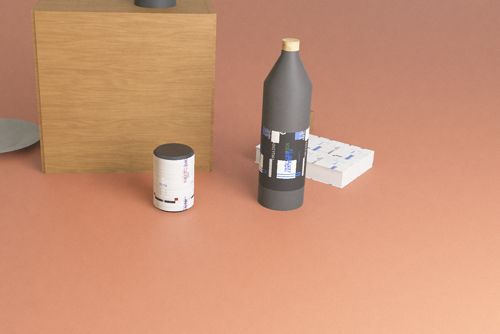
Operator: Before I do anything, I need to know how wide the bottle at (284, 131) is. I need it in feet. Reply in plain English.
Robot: The span of the bottle at (284, 131) from edge to edge is 0.3 ft.
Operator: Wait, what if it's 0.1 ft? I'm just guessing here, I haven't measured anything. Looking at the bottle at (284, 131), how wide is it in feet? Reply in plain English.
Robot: For the bottle at (284, 131), the width is 0.3 ft.
